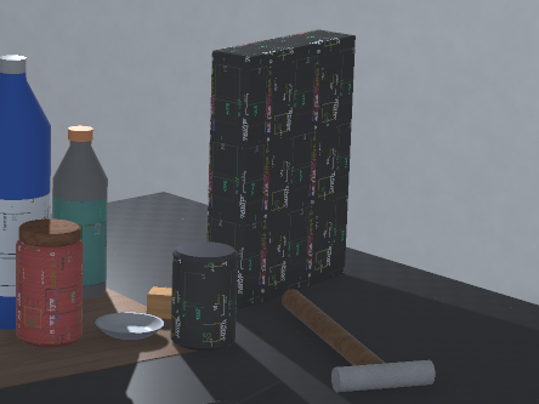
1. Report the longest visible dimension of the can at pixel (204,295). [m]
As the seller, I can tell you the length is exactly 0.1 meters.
0.1 meters.
